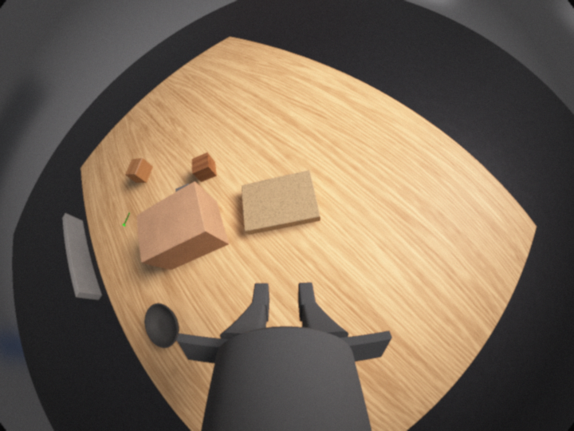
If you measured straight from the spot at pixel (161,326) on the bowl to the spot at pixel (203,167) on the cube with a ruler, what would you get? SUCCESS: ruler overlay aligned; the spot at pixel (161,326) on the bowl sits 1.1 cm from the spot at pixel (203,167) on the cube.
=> Roughly 31.7 cm. The 1.1 cm figure must have the wrong number or unit.
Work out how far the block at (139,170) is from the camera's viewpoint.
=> Approx. 43 cm
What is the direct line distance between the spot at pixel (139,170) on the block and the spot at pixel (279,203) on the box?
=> Approx. 35.4 cm
